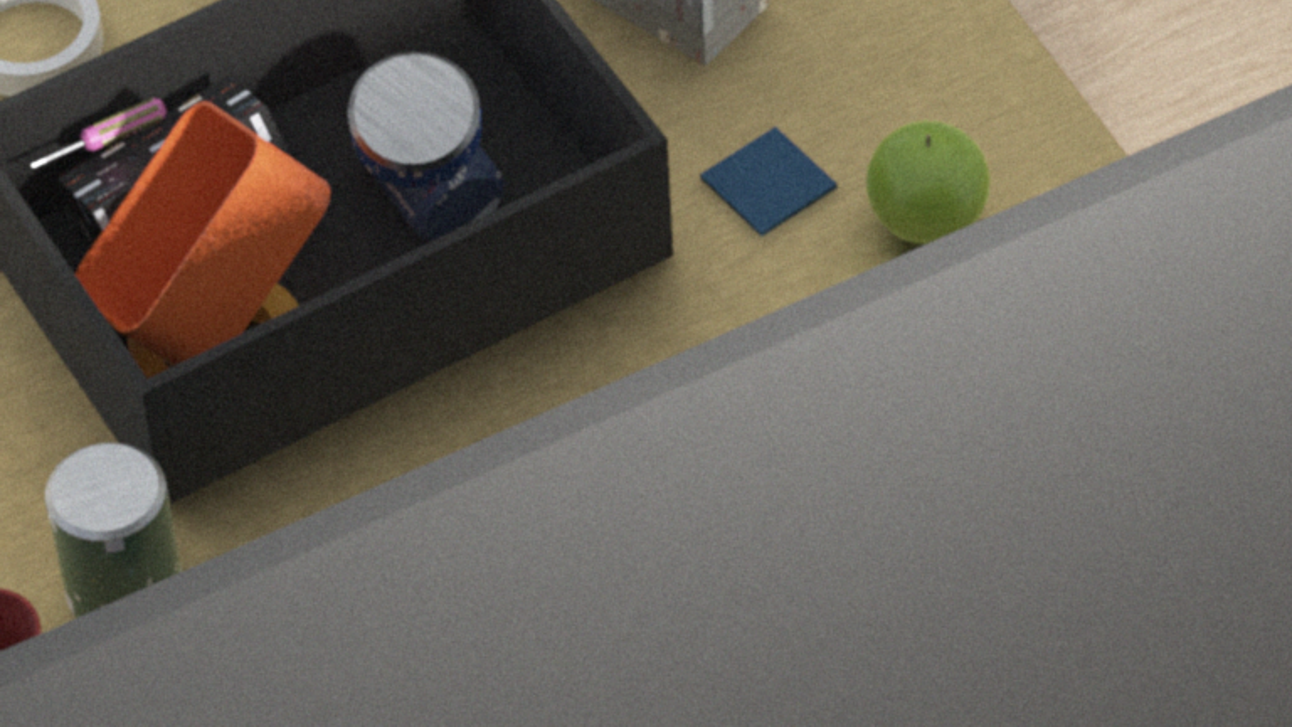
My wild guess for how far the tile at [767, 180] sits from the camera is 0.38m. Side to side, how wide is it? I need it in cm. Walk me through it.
Depth: about 355.6 cm
Opposite edges: (730, 206), (806, 156)
Size in the image = sqrt((806 - 730)^2 + (206 - 156)^2) = 91 px
Focal length: about 5370 px
Actual size = depth * size in the image / focal length = 355.6 * 91 / 5370 = 6.0 cm
